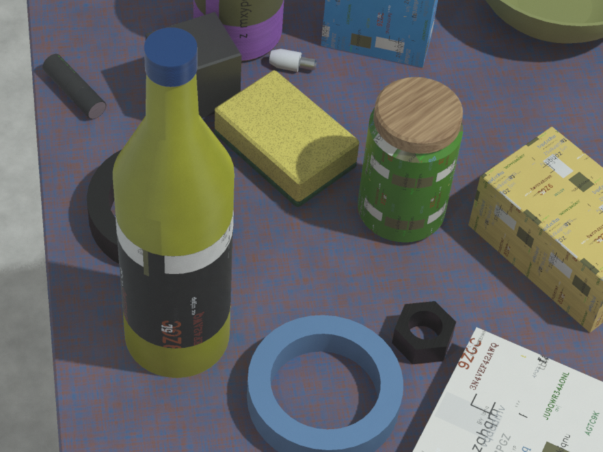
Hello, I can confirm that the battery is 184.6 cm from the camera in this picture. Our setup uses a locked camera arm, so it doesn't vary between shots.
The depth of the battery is 184.6 cm.
